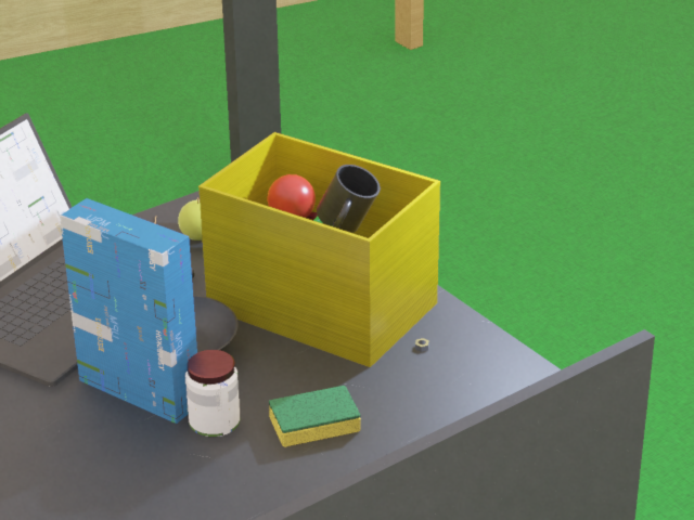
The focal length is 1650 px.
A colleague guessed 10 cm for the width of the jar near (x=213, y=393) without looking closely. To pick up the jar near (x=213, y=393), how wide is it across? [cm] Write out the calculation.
Distance ≈ 228.0 cm
Opposite edges: (188, 395), (238, 391)
Apparent size = √((238 − 188)² + (395 − 391)²) = 50 px
Actual size = distance × apparent size ÷ focal length = 228.0 × 50 ÷ 1650 = 6.9 cm
